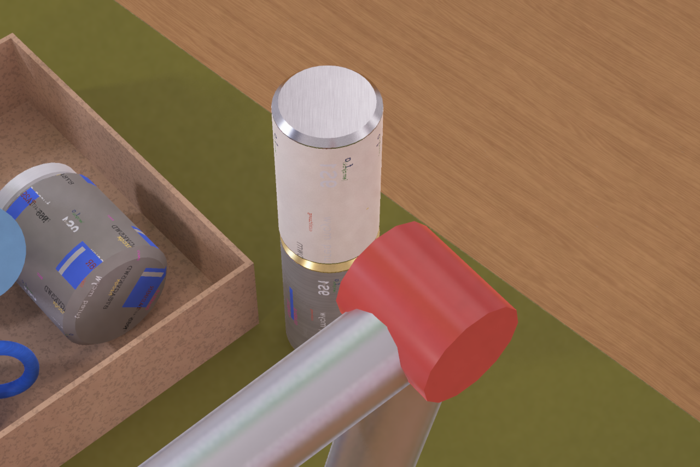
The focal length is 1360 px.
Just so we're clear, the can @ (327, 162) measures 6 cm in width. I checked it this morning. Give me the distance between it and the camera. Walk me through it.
True size: about 6.0 cm (from the question)
Endpoints: (275, 165), (380, 165)
Apparent size = 380 - 275 = 105 px
Distance = focal length * true size / apparent size = 1360 * 6.0 / 105 = 77.7 cm
